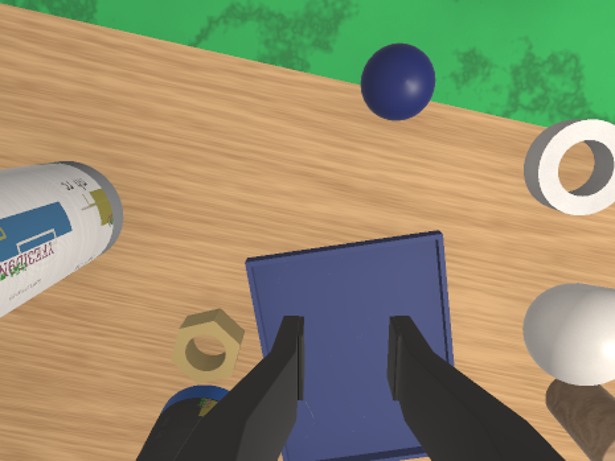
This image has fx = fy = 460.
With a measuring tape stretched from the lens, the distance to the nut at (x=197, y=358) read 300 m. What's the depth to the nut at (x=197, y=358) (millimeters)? That 300 m doesn't fit this picture. I'd estimate 298mm.
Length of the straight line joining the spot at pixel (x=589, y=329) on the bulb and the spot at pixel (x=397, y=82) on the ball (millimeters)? 166mm
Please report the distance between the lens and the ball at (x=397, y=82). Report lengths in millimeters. 231mm
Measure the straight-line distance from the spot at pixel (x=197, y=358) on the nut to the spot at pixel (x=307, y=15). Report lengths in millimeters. 218mm
